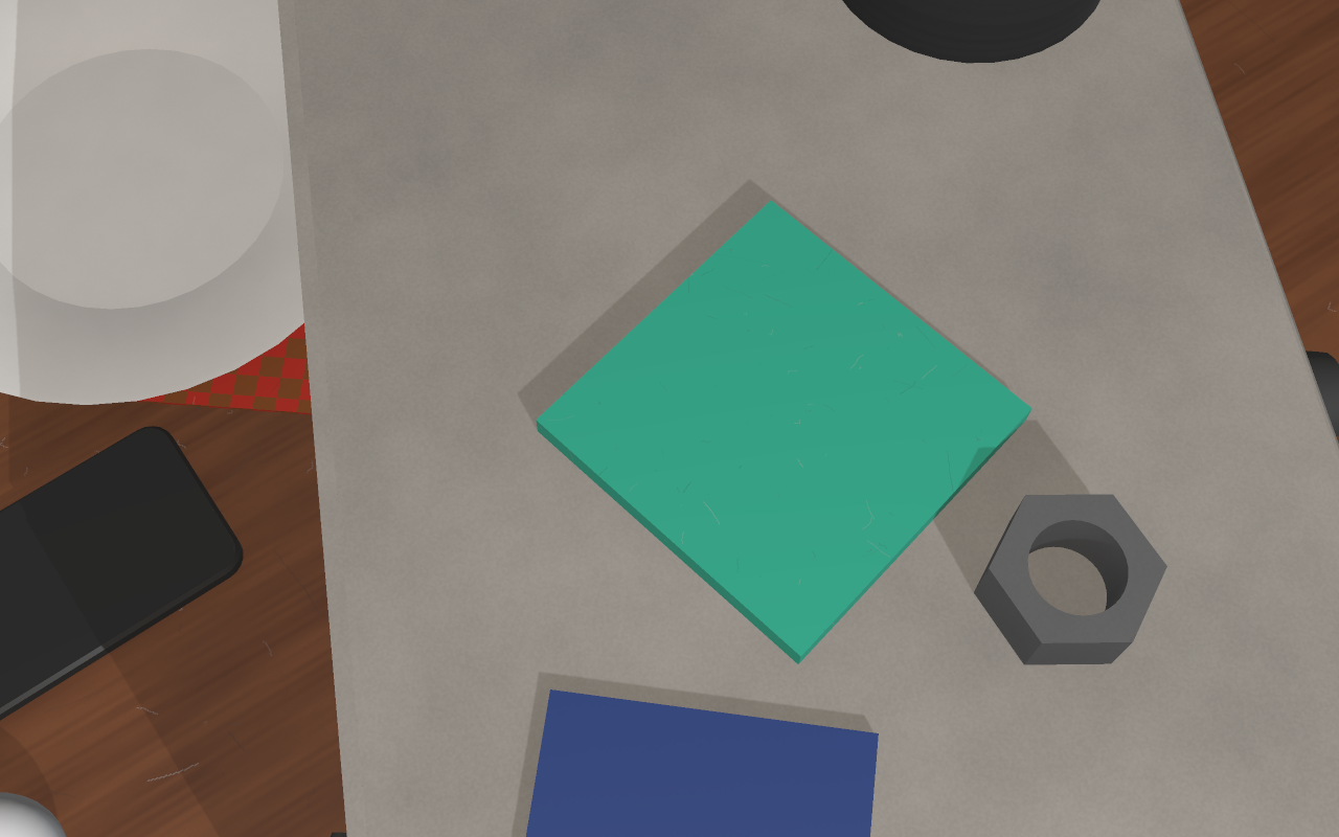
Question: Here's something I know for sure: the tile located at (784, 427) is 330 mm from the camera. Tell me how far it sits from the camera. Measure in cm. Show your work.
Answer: Depth = 33.0 cm (your figure)
There's nothing to calculate: the depth is 33.0 cm.
